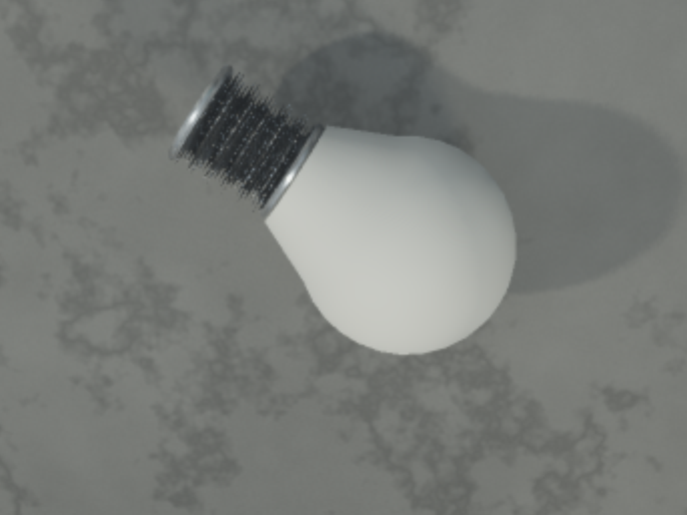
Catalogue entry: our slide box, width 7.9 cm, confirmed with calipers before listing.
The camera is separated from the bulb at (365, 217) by 20.5 cm.
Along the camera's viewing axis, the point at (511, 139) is 24.3 cm out.
